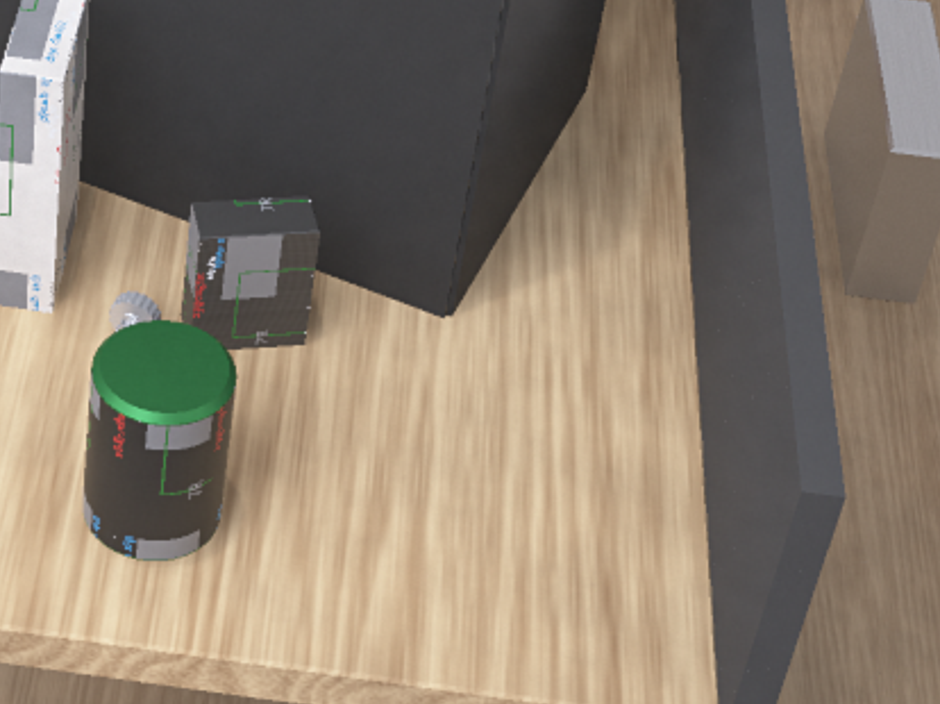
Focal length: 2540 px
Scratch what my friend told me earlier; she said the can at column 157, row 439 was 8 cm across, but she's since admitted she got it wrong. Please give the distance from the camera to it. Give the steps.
True size ≈ 7.1 cm
Opposite edges: (86, 435), (227, 445)
Apparent size = √((227 - 86)² + (445 - 435)²) = 141 px
Distance = focal length × true size / apparent size = 2540 × 7.1 / 141 = 127.9 cm
